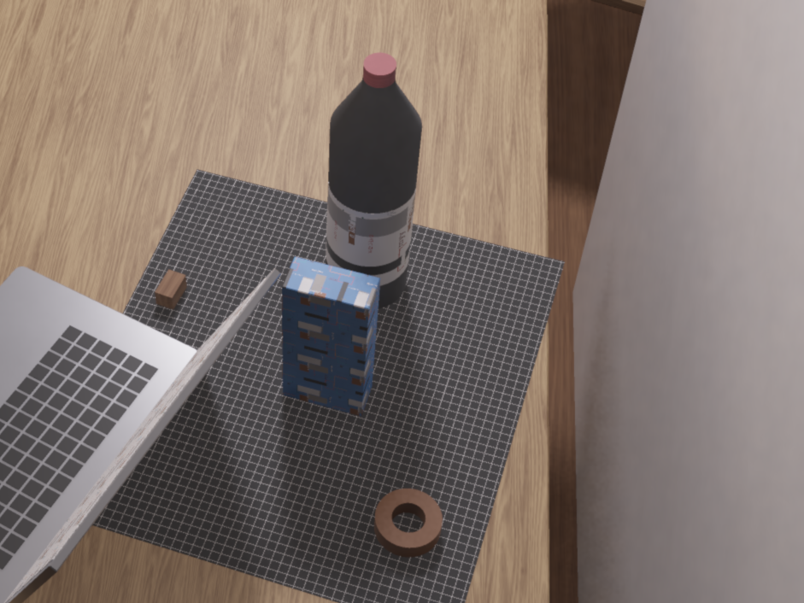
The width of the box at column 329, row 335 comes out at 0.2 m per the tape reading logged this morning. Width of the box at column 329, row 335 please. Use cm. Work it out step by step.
Real size = 20.0 cm (your figure)
So the width is 20.0 cm.
